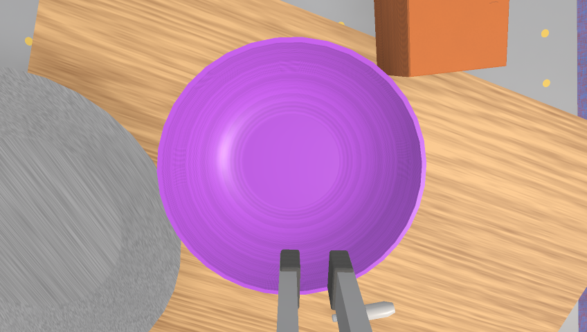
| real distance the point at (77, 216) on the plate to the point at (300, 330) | 21 centimeters. |
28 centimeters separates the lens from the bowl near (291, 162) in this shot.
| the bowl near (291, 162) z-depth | 28 centimeters. |
